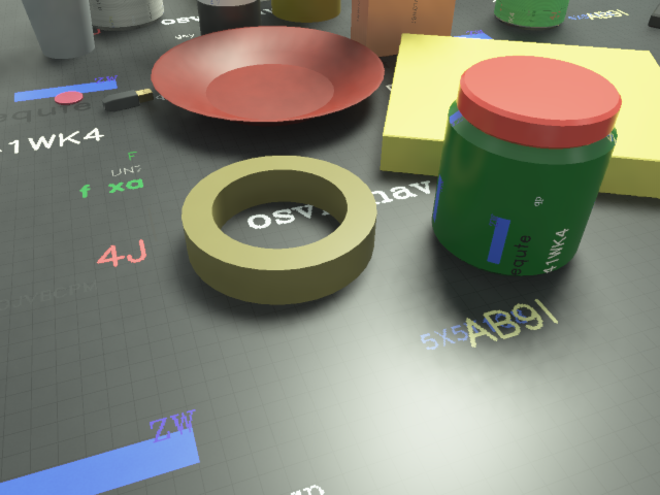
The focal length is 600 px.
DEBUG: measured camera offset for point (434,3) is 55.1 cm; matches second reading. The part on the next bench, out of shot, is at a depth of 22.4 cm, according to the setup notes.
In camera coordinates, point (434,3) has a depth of 55.1 cm.
